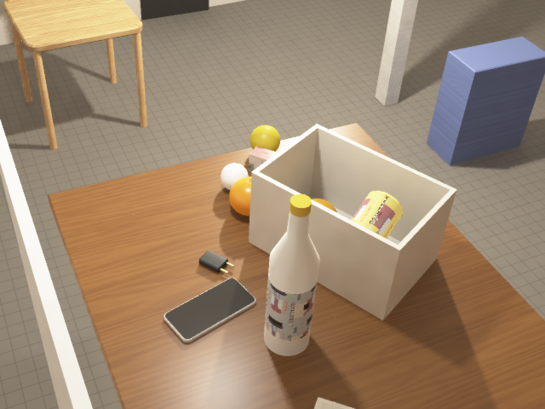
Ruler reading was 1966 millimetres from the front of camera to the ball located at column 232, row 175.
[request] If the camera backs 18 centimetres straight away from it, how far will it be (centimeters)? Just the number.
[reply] 214.6
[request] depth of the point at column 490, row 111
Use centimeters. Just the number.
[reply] 381.2
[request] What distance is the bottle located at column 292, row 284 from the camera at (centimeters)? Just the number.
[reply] 143.9
